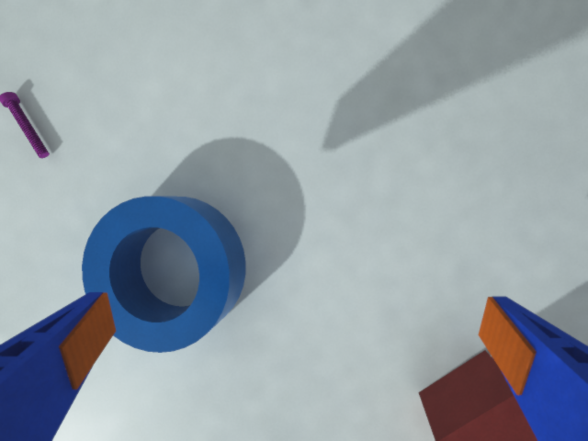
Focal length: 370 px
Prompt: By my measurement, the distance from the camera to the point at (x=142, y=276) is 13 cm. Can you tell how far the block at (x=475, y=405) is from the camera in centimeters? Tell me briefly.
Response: 9.6 cm.

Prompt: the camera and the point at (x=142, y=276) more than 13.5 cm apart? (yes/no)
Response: No.

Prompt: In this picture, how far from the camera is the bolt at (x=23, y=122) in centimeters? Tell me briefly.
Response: The camera is 12.9 cm from the bolt at (x=23, y=122).

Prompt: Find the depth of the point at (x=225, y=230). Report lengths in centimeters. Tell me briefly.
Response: The depth is 11.5 cm.

